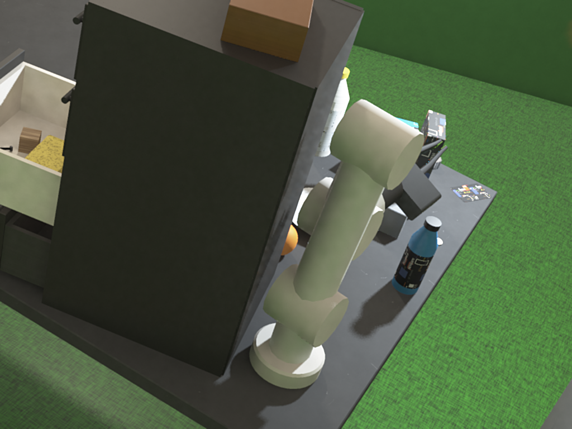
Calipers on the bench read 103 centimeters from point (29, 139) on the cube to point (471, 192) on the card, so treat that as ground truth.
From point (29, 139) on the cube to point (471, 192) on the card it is 103 centimeters.
